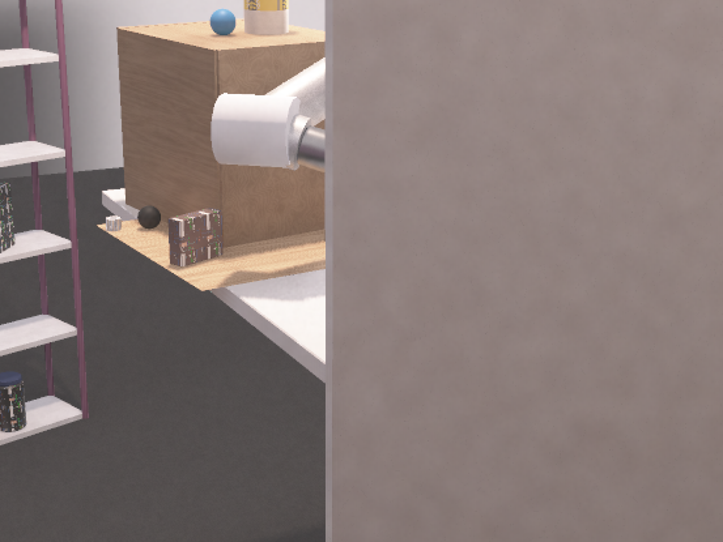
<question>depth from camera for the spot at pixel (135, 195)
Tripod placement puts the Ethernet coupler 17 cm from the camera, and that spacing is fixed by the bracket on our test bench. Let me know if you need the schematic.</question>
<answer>Around 231 cm.</answer>
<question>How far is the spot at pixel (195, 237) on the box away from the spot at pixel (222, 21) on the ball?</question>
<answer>Around 40 cm.</answer>
